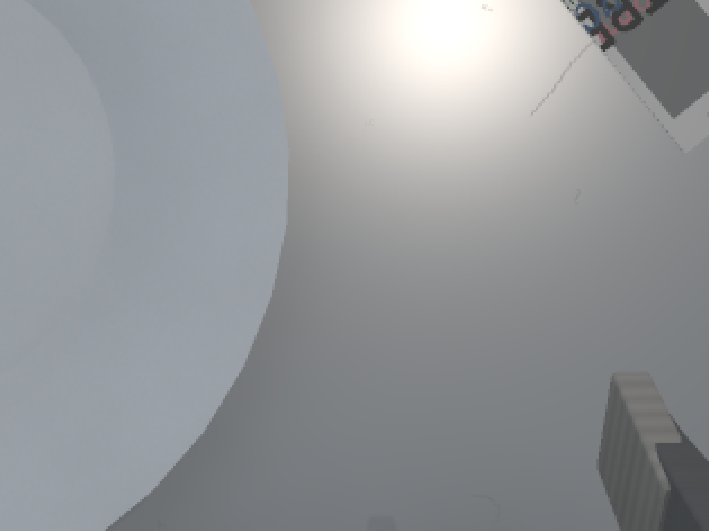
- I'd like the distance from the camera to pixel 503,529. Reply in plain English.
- The camera is 222 millimeters from pixel 503,529.
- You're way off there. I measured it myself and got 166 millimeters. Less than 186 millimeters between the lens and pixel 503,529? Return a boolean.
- True
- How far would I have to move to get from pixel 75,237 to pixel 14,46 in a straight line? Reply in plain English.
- Straight line: 34 millimeters.
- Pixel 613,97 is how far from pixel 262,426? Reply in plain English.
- It comes to 83 millimeters.
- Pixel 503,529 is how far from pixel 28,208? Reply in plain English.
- I get 95 millimeters.
